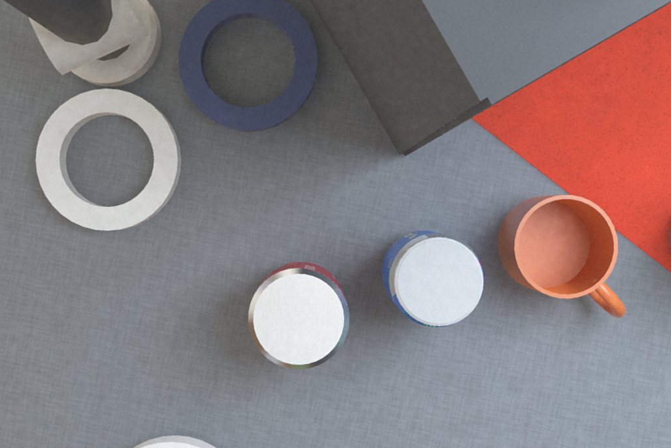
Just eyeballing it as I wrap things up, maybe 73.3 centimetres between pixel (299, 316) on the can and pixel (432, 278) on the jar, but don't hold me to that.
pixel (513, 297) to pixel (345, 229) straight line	14.9 centimetres
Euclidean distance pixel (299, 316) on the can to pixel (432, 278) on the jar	10.1 centimetres
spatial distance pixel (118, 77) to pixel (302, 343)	26.1 centimetres
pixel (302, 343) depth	84.7 centimetres
